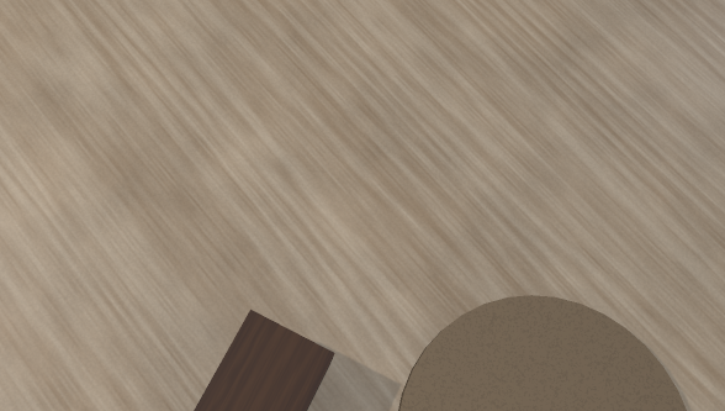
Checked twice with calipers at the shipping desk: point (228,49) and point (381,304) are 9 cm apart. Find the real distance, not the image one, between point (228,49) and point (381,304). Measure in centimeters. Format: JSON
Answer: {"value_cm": 9}
